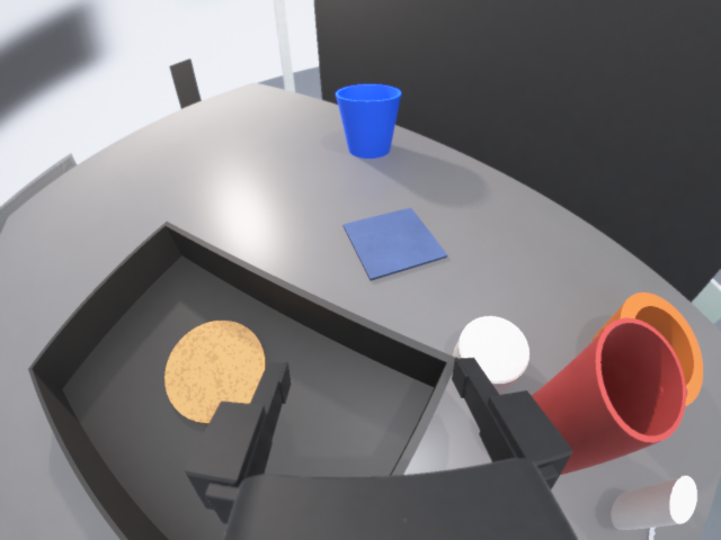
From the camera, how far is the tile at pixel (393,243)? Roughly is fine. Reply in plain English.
The camera is 29 cm from the tile at pixel (393,243).
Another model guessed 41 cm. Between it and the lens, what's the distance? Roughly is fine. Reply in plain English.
Somewhere near 29 cm.
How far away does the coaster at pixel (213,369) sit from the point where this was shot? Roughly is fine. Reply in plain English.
Its depth is about 21 cm.
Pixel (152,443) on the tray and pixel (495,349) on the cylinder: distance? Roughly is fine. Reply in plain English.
26 cm
